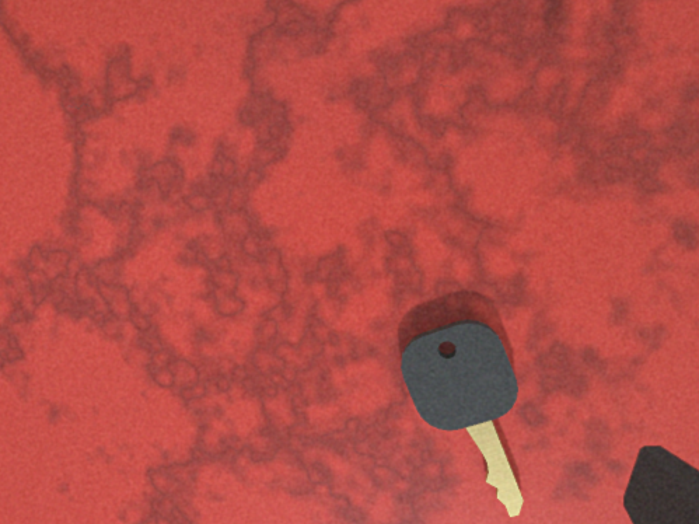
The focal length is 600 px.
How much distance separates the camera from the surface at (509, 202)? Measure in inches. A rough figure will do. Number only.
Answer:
5
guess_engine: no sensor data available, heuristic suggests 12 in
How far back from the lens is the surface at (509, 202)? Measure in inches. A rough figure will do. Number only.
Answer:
5
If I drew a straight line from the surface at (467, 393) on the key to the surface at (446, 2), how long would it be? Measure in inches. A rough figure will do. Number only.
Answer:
3
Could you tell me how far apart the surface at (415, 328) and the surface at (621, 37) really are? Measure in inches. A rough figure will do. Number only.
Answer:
3
